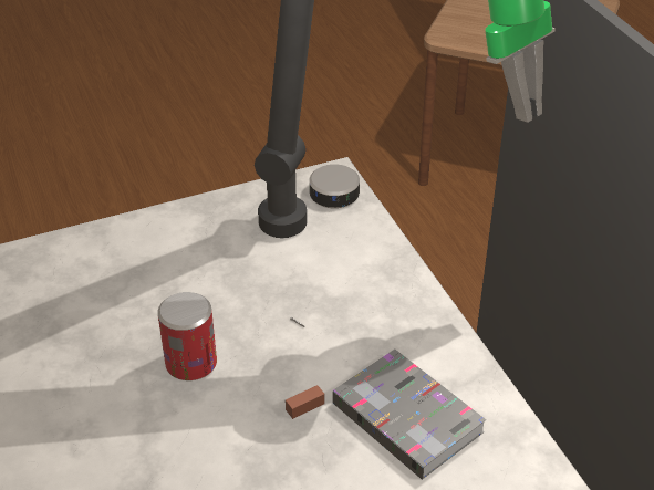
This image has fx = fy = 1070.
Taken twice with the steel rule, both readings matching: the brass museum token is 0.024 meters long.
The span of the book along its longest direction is 0.17 meters.
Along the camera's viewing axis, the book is 1.42 meters out.
